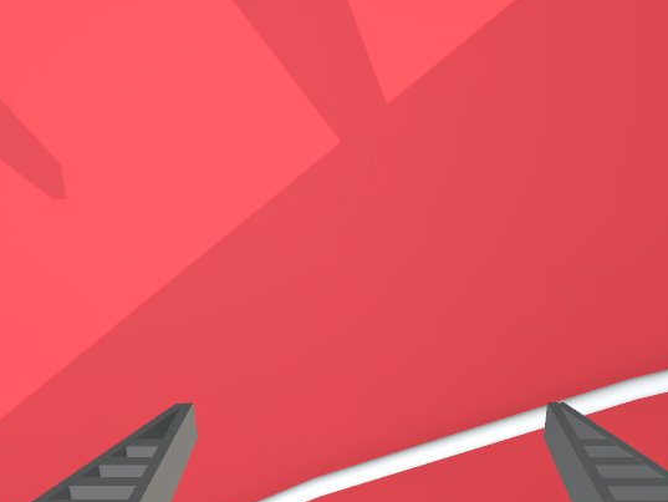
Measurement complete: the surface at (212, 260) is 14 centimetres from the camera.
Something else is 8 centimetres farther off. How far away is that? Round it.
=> Going by the figure you gave, it's 22 centimetres.
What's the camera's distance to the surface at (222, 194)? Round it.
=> Depth: 13 centimetres.
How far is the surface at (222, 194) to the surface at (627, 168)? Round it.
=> 9 centimetres
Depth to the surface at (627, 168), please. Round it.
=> 12 centimetres from the camera.
